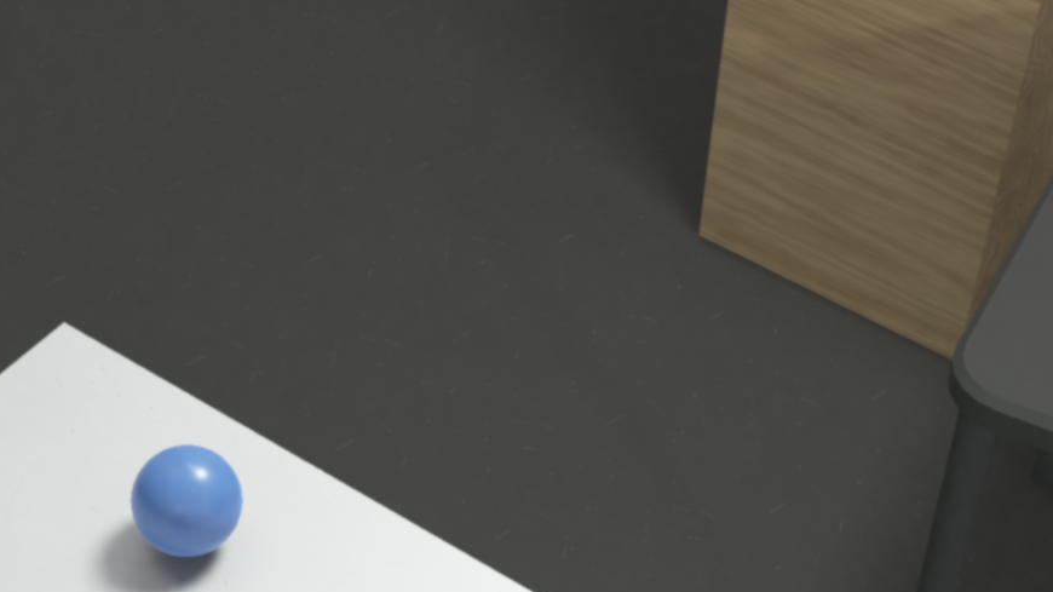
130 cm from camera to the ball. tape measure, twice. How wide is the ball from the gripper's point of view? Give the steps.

Distance from the camera = 130.0 cm (from the question)
Edge pixels: (131, 500), (242, 500)
Span in pixels = 242 - 131 = 111 px
Focal length ≈ 2610 px
Real span = distance from the camera * span in pixels / focal length = 130.0 * 111 / 2610 = 5.5 cm
